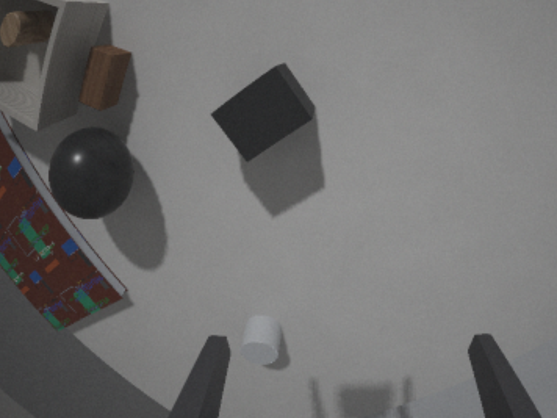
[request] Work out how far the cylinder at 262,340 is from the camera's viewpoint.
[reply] Approximately 28 cm
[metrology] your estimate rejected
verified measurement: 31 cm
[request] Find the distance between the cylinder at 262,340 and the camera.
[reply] 31 cm
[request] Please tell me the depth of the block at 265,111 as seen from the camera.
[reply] Approximately 20 cm
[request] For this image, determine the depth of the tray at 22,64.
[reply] Approximately 24 cm
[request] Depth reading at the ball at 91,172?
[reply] Approximately 22 cm
